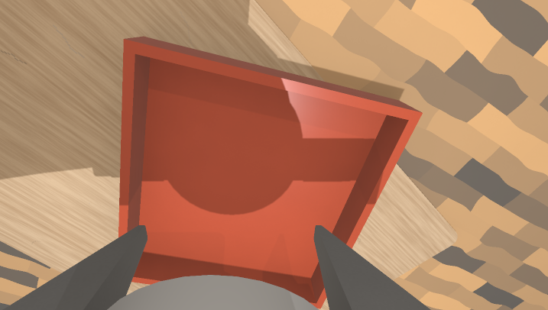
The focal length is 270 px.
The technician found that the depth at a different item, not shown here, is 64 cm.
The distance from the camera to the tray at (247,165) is 15 cm.
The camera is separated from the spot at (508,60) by 14 cm.
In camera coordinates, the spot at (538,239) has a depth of 19 cm.
